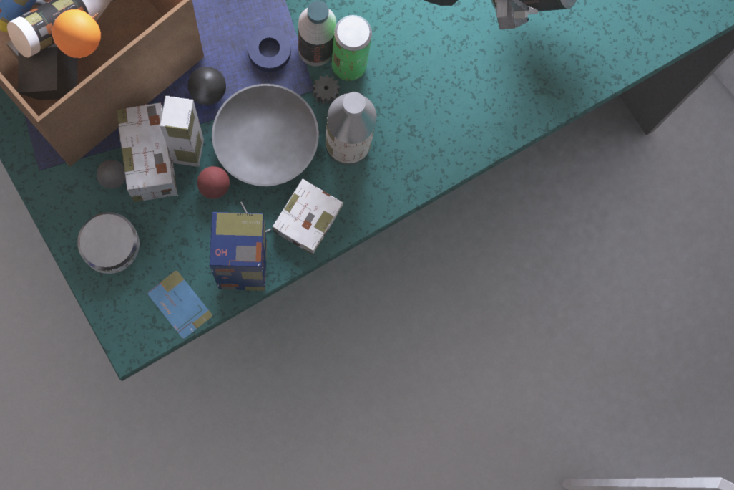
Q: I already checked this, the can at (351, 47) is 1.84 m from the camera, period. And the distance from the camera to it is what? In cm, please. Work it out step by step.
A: Distance = 184.0 cm (your figure)
Answer: 184.0 cm
